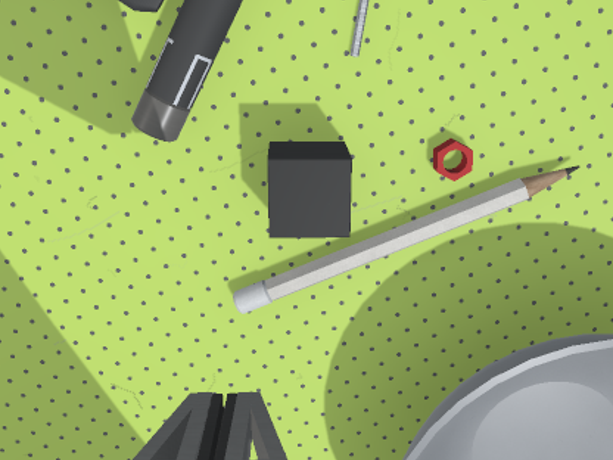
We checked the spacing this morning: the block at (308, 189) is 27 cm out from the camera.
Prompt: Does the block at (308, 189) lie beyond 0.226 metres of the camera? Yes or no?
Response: yes

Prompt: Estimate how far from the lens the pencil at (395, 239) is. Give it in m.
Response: 0.307 metres

